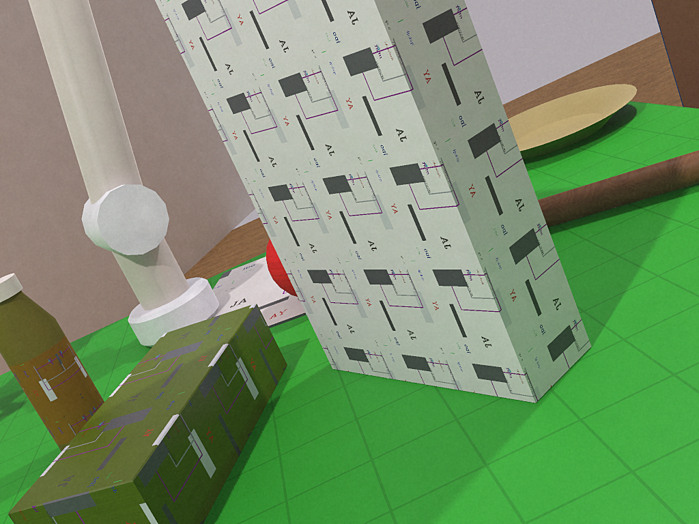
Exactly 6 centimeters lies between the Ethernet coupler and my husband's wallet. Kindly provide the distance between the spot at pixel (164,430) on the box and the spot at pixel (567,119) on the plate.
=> 68.5 centimeters
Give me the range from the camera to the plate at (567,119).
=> 97.7 centimeters
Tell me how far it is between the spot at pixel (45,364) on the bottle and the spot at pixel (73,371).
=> 2.4 centimeters
